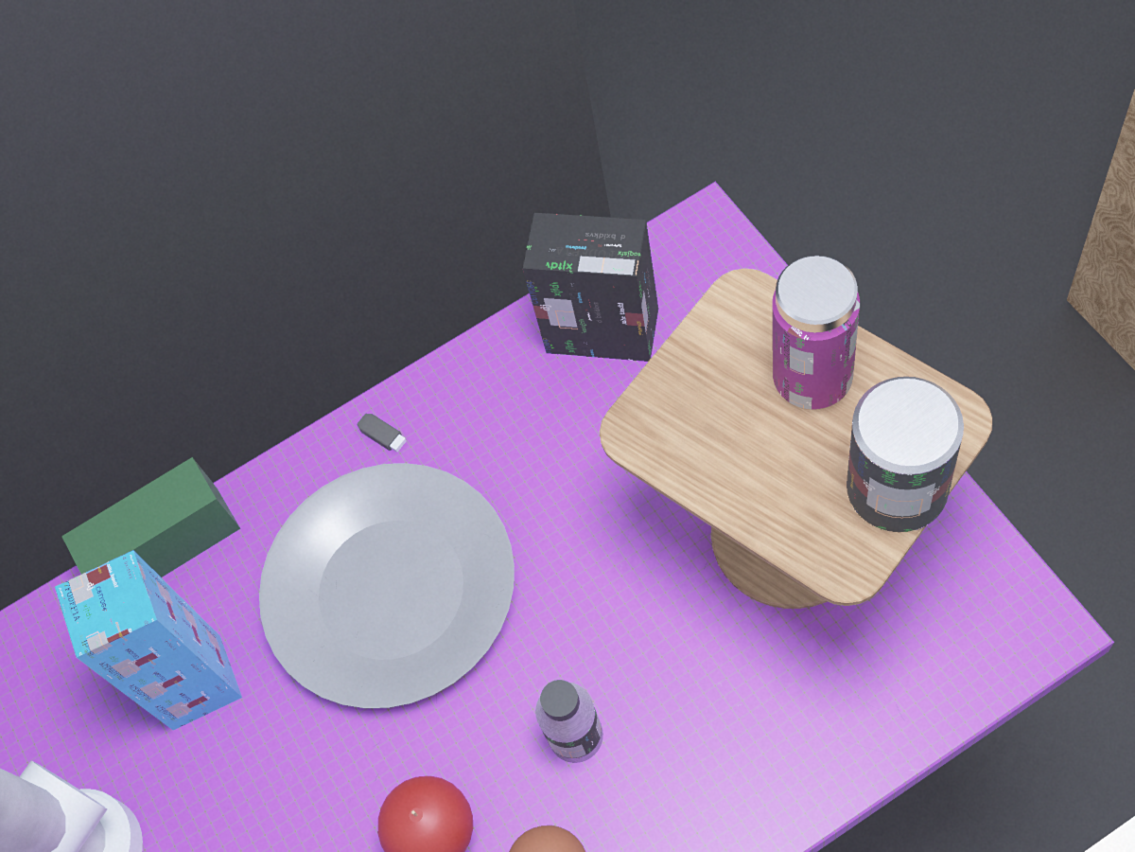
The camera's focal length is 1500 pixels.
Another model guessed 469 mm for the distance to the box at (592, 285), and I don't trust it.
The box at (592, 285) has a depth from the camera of 1327 mm.
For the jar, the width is 59 mm.
